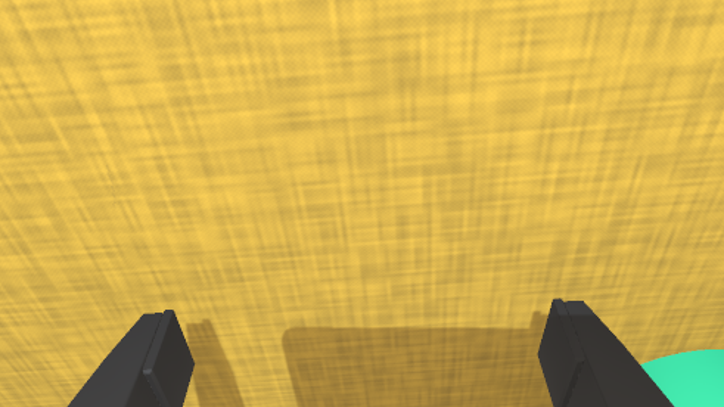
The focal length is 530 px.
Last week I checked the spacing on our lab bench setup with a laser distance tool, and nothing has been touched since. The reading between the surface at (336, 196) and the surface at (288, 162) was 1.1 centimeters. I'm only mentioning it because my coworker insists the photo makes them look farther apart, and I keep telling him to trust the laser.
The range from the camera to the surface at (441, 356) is 12.7 centimeters.
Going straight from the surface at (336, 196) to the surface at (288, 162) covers 1.1 centimeters.
